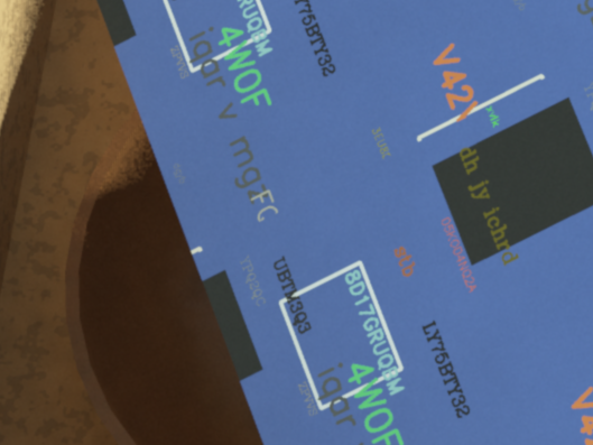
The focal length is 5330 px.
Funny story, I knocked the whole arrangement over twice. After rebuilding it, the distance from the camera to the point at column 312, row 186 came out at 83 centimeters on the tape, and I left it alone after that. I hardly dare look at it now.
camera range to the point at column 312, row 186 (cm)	83
